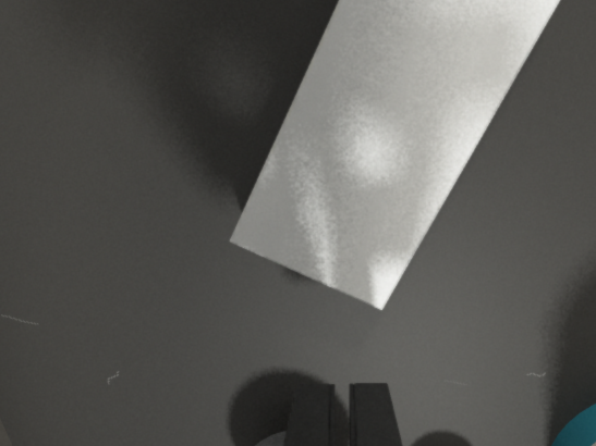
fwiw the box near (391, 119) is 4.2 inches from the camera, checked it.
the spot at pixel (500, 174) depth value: 4.9 inches.
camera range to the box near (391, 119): 4.2 inches.
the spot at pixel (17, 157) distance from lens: 5.2 inches.
